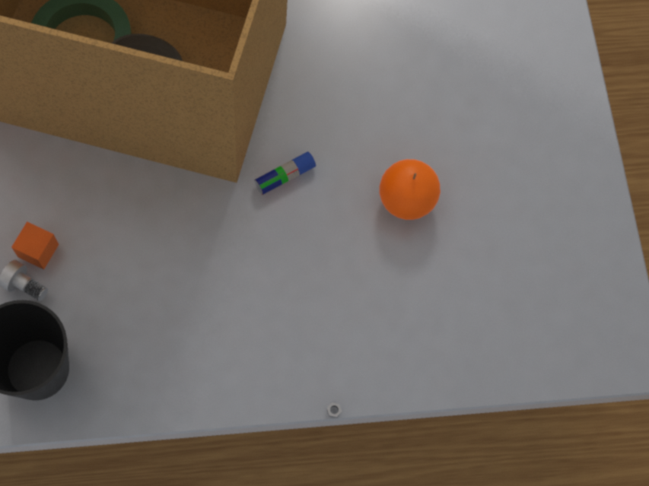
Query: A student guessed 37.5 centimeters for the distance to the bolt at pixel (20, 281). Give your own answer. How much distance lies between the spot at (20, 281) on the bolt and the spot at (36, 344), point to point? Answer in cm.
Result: 6.4 centimeters
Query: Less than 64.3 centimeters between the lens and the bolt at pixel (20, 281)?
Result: no
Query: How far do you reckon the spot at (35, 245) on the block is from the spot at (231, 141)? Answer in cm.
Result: 22.3 centimeters
